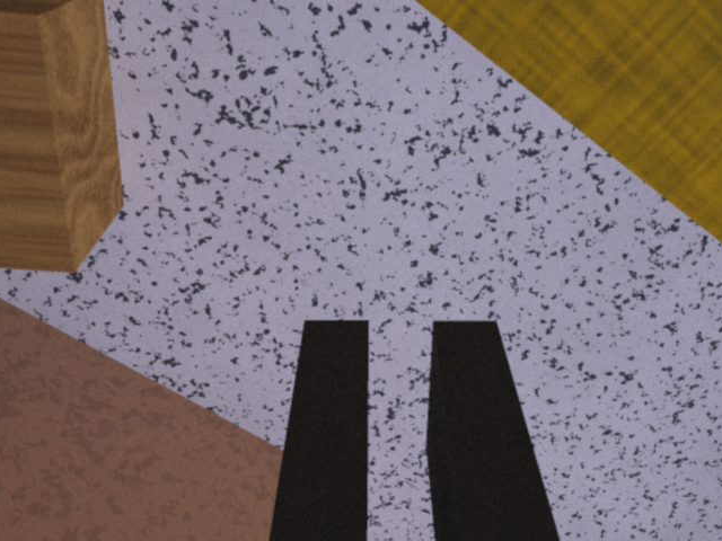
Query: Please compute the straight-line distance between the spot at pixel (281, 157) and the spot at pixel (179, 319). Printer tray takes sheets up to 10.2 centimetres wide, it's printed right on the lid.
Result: 5.4 centimetres
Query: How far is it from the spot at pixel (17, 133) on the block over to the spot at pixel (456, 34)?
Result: 9 centimetres
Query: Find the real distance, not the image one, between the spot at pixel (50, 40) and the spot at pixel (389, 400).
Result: 12.6 centimetres
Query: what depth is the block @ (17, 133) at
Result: 12.9 centimetres
